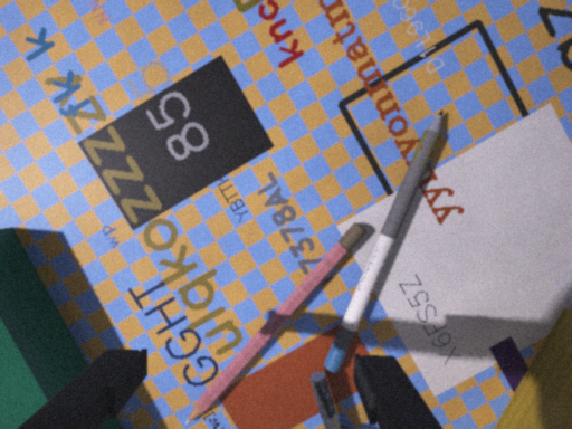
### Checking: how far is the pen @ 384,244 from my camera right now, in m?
0.154 m

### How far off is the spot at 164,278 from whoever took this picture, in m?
0.163 m

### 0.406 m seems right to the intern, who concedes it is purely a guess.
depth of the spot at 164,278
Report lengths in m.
0.163 m

